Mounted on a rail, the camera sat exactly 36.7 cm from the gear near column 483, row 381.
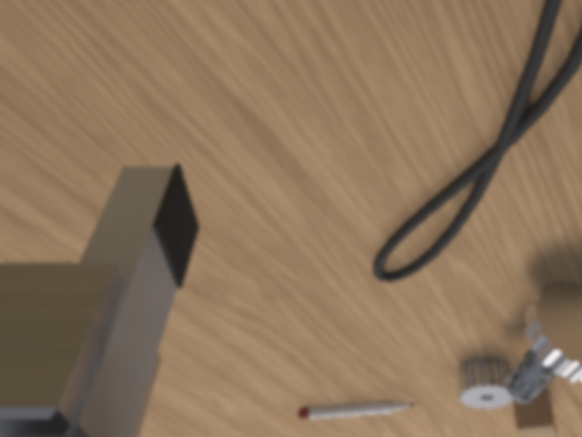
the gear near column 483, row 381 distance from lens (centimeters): 36.7
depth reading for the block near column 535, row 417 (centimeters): 39.5
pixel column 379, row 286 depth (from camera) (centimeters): 32.5
